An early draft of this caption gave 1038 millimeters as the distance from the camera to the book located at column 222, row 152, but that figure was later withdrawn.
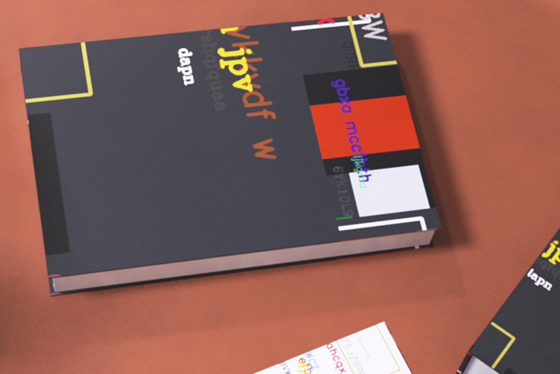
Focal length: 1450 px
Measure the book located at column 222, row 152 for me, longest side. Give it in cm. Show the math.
Distance ≈ 68.5 cm
Opposite edges: (34, 172), (413, 123)
Apparent span = √((413 − 34)² + (172 − 123)²) = 382 px
Real span = distance × apparent span / focal length = 68.5 × 382 / 1450 = 18.0 cm
